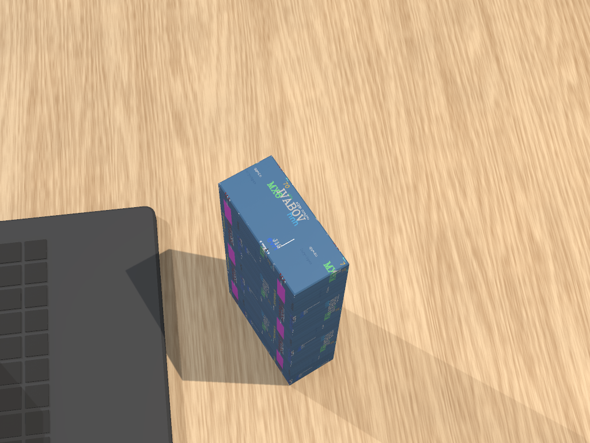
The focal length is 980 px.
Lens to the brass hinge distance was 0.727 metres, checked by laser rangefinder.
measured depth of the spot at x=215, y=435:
0.689 metres.
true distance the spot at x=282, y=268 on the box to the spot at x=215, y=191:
0.229 metres.
